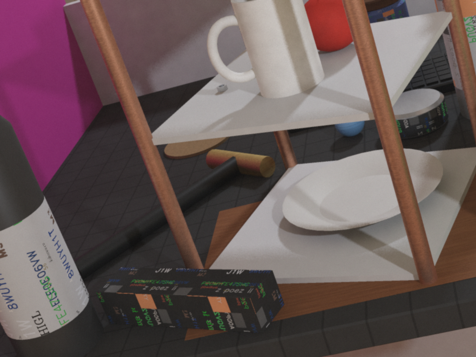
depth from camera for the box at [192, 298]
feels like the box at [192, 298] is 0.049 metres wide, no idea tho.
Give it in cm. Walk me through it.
Actual size ≈ 5.9 cm
Edges: (189, 328), (190, 268)
Size in the image = √((190 − 189)² + (328 − 268)²) = 60 px
Focal length ≈ 900 px
Distance from the camera = focal length × actual size / size in the image = 900 × 5.9 / 60 = 88.5 cm
